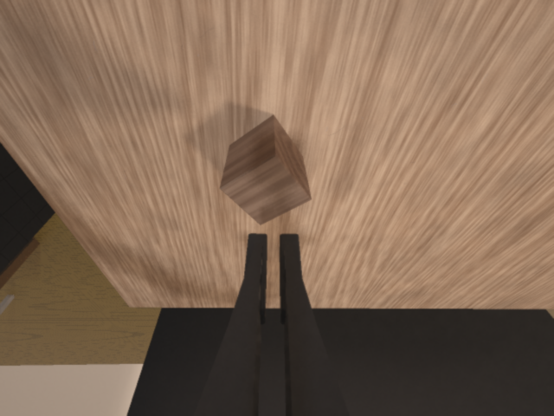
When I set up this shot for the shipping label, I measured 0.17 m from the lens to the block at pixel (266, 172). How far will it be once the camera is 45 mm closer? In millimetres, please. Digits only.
125

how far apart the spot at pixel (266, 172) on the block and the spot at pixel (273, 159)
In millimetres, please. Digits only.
12

